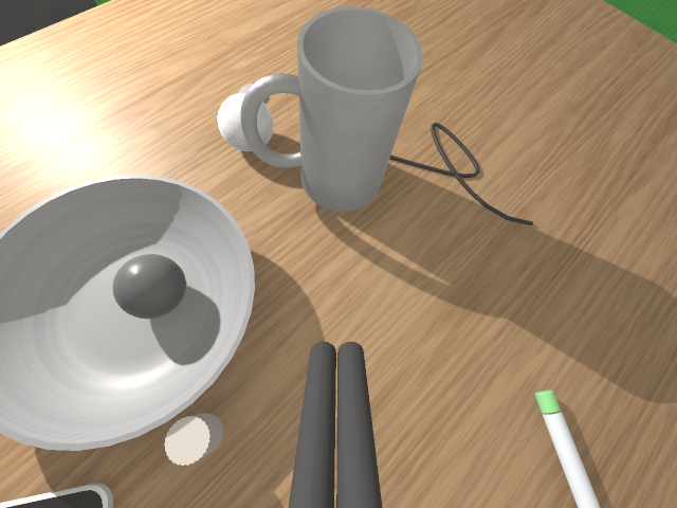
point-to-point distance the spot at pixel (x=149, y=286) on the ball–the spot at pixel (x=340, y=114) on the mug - 14.2 centimetres
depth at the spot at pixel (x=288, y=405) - 21.2 centimetres
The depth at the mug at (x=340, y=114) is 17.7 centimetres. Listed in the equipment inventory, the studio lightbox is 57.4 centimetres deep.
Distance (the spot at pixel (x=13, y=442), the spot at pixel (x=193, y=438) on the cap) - 11.3 centimetres
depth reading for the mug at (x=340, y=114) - 17.7 centimetres
